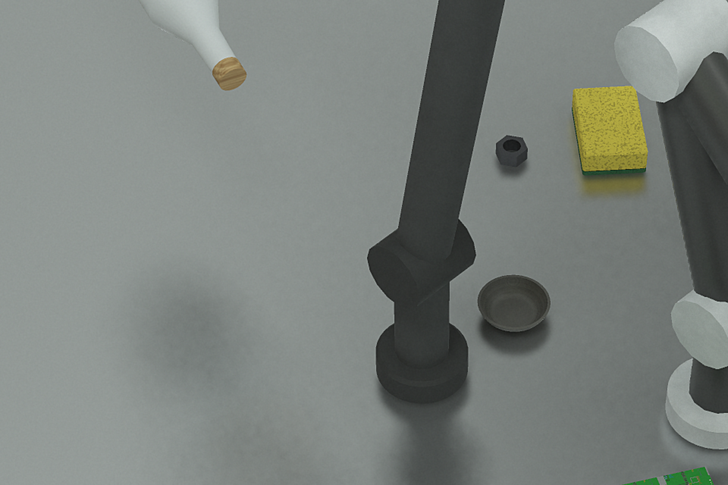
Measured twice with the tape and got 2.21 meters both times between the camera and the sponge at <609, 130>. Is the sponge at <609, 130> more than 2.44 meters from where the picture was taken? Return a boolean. False
